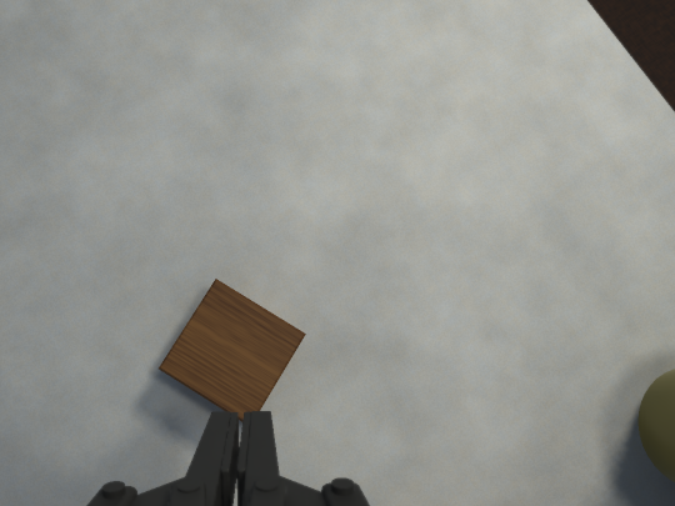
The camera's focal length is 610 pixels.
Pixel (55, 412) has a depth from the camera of 0.272 meters.
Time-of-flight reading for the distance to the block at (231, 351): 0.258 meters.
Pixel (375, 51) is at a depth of 0.326 meters.
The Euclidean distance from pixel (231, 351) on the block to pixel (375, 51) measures 0.176 meters.
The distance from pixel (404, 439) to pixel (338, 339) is 0.056 meters.
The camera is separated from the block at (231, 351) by 0.258 meters.
